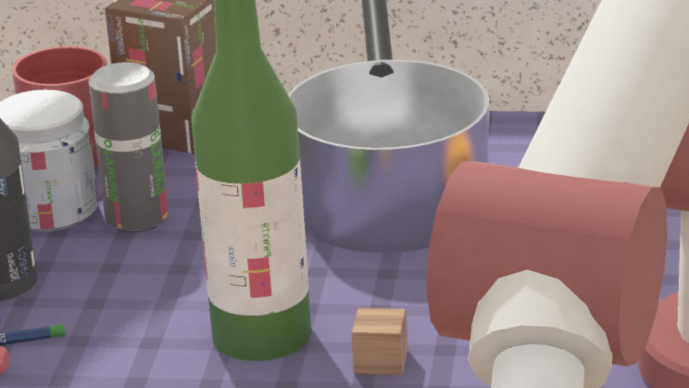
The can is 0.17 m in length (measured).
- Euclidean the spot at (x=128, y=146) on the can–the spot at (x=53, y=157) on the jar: 0.08 m
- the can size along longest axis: 0.17 m
